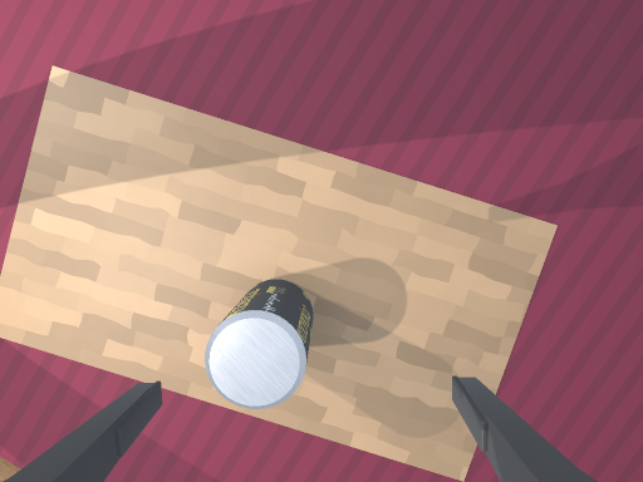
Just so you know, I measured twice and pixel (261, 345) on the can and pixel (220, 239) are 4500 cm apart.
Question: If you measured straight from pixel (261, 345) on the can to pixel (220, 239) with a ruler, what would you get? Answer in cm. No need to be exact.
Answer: I think there's been a mix-up: it looks like 15 cm, not 4500 cm.

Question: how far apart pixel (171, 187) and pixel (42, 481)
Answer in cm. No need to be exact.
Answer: 33 cm

